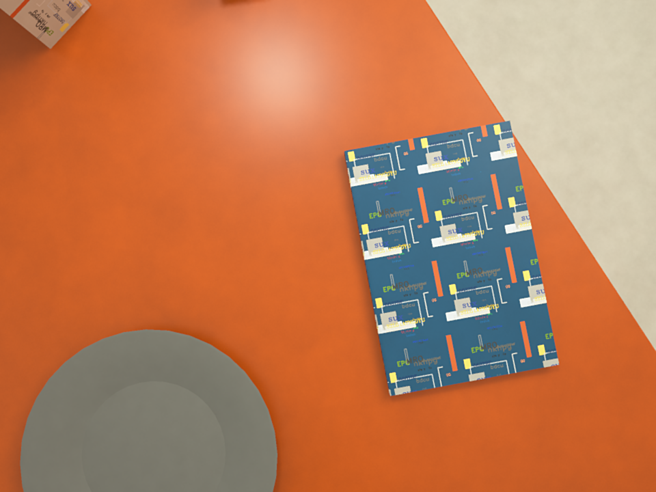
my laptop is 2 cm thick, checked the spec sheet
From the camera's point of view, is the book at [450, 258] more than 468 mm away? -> yes
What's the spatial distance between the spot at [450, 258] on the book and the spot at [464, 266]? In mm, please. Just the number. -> 15
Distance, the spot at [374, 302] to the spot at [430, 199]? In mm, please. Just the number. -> 113
